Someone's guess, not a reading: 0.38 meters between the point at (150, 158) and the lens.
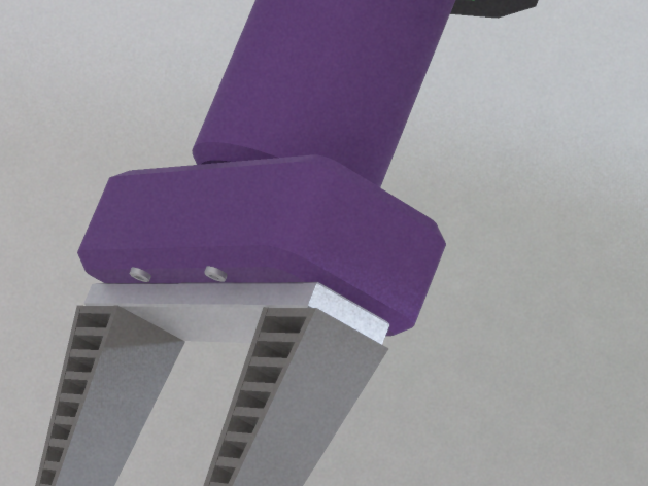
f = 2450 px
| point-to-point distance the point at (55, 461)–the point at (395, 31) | 0.129 meters |
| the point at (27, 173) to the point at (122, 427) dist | 0.226 meters |
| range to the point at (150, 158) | 0.79 meters |
